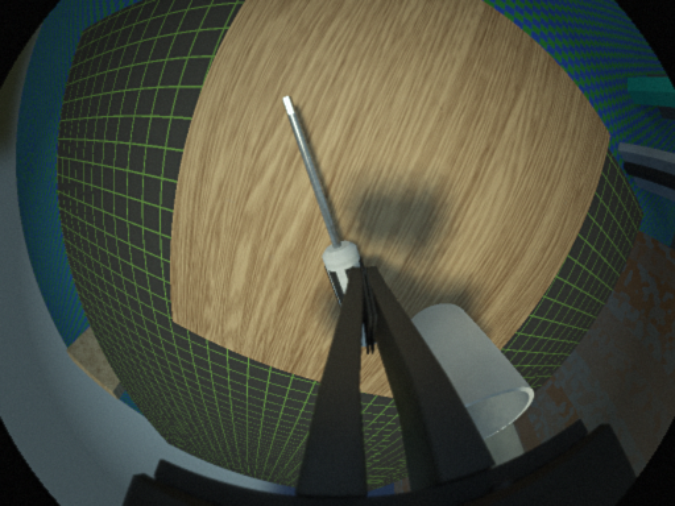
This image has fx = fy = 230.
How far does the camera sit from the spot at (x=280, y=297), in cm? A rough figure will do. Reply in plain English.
I'd say 16cm.

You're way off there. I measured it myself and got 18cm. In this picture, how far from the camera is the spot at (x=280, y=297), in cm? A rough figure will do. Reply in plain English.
Depth: 18cm.

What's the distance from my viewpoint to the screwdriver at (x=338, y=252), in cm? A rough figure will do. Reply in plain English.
The camera is 14cm from the screwdriver at (x=338, y=252).

